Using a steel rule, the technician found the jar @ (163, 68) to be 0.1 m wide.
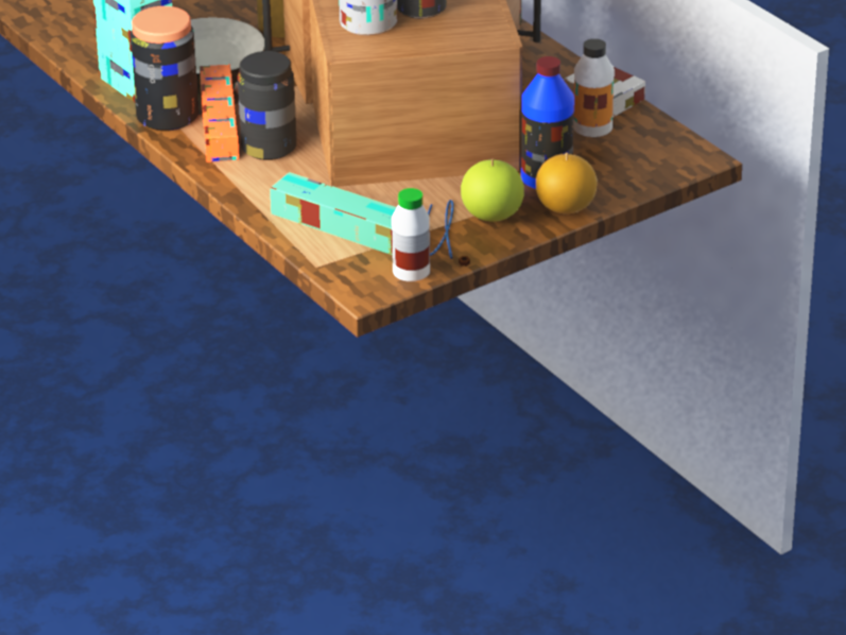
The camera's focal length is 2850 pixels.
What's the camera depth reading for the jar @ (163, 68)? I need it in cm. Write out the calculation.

True span ~ 10.0 cm, as given
Endpoints: (133, 70), (196, 66)
Apparent span = sqrt((196 - 133)**2 + (70 - 66)**2) = 63 px
Distance from the camera = focal length * true span / apparent span = 2850 * 10.0 / 63 = 452.4 cm
